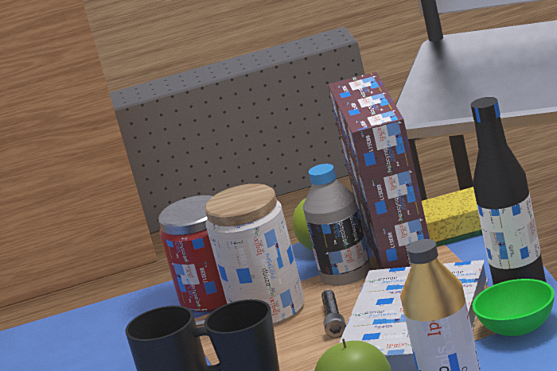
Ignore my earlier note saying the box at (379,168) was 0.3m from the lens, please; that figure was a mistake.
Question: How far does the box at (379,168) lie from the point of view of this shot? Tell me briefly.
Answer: The z-distance from the camera to the box at (379,168) is 2.2m.

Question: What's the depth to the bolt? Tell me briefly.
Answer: The distance from the camera to the bolt is 2.2m.

